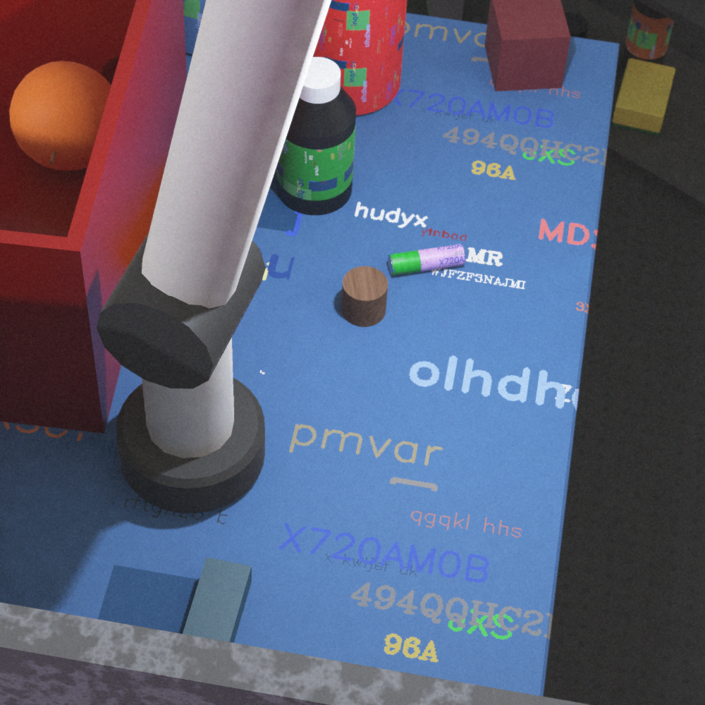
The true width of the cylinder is 2.9 centimeters.
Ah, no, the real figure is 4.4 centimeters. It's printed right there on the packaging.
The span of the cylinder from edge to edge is 4.4 centimeters.
